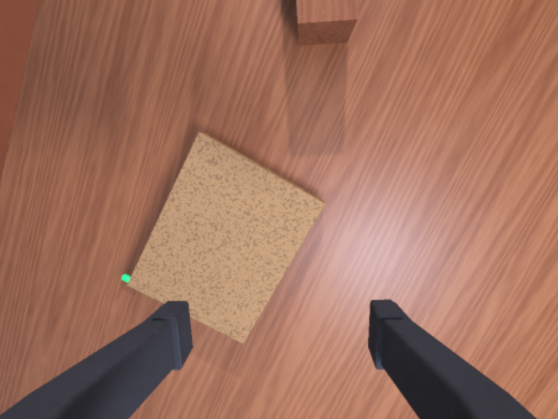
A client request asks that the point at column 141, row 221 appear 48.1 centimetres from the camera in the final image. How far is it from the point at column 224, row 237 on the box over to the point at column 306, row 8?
20.5 centimetres
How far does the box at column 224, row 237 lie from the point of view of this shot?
33.2 centimetres
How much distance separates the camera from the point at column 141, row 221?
36 centimetres
